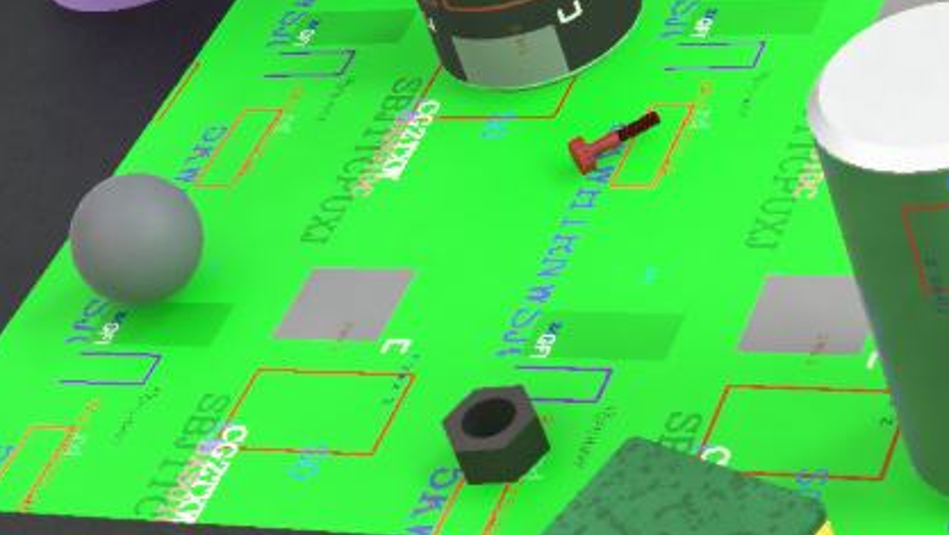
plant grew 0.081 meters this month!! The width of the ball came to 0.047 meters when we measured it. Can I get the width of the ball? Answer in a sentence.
The stated value is 0.047 meters.
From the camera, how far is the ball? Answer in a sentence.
It's 0.976 meters away.
